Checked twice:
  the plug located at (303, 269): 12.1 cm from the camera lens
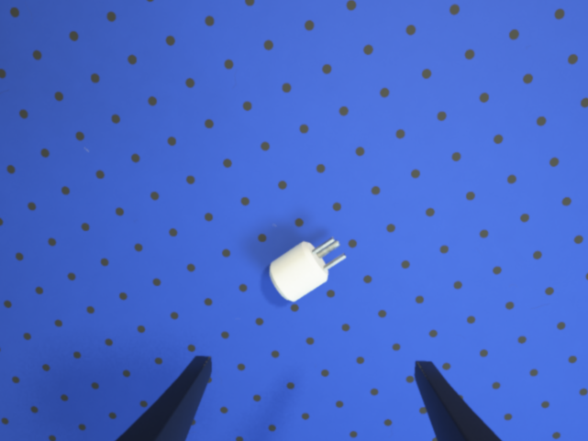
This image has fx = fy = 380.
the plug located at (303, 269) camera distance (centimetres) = 12.1
